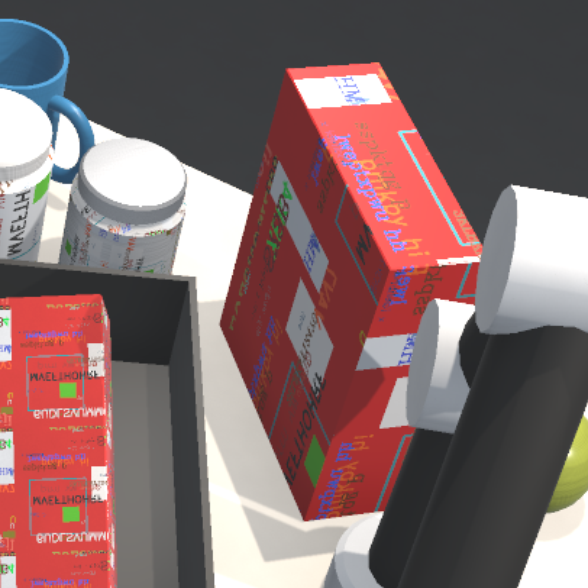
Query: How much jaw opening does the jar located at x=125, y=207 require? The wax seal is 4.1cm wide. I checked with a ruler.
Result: 7cm
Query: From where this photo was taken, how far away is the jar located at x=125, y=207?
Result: 117.7cm
